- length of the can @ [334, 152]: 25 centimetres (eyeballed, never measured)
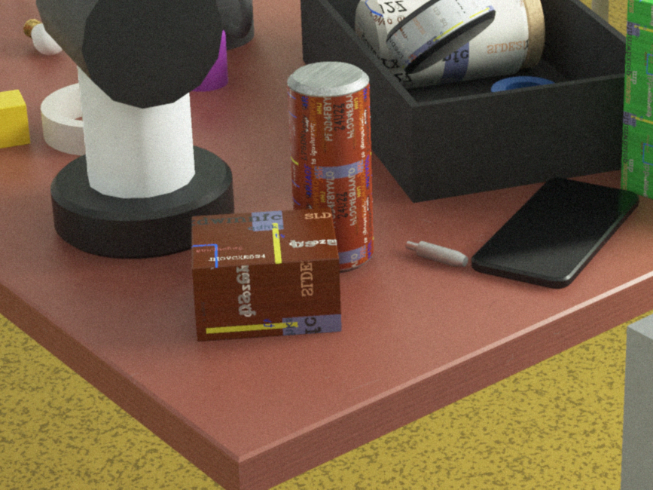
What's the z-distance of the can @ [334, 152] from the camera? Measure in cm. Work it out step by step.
Physical size: about 11.2 cm
Edge pixels: (327, 61), (334, 232)
Size in the image = sqrt((334 - 327)^2 + (232 - 61)^2) = 171 px
Focal length: about 1790 px
Distance from the camera = focal length * physical size / size in the image = 1790 * 11.2 / 171 = 117.2 cm
